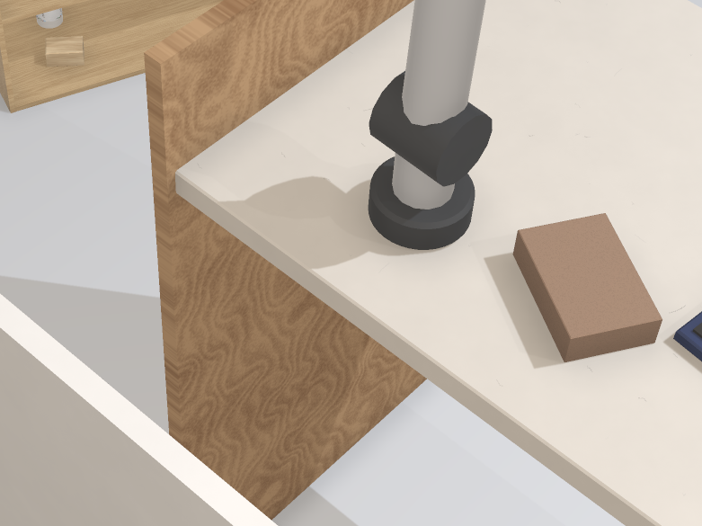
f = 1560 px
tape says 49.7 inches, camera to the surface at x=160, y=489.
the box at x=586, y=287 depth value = 60.3 inches
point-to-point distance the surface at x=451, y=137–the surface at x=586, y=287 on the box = 8 inches
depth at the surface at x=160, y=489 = 49.7 inches
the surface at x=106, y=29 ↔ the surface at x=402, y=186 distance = 67.1 inches
